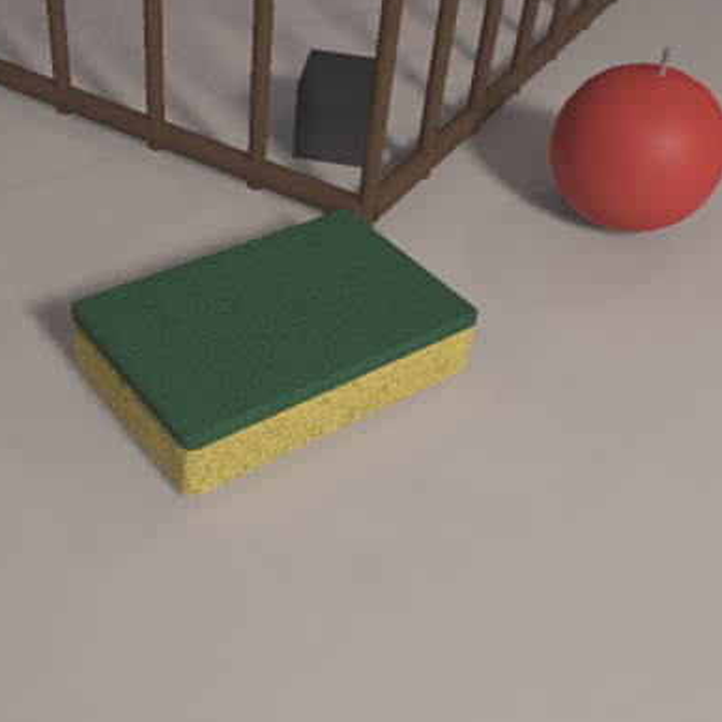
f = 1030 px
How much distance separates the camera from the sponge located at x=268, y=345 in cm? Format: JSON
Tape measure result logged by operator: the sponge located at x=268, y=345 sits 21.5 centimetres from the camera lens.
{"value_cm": 21.5}

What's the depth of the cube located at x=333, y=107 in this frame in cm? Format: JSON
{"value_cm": 29.8}

